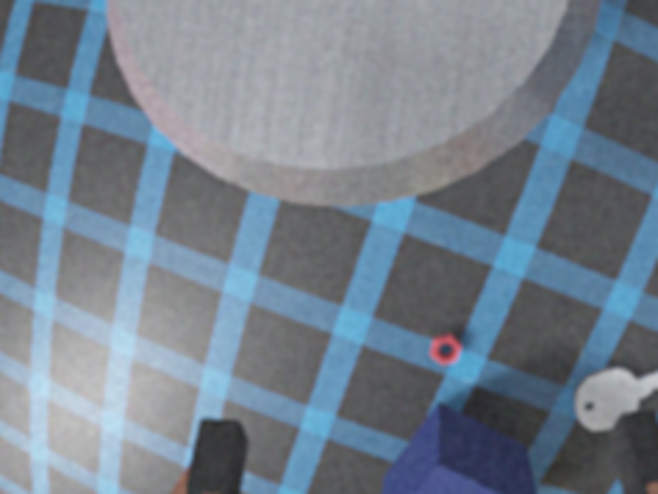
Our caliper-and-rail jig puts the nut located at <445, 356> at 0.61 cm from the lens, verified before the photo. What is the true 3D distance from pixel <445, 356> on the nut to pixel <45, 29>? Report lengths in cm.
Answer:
I'd say 21 cm.
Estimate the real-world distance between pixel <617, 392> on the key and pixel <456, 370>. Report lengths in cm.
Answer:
Approximately 6.4 cm.
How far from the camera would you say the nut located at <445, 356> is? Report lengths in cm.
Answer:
That 0.61 cm doesn't fit this picture. I'd estimate 18.8 cm.
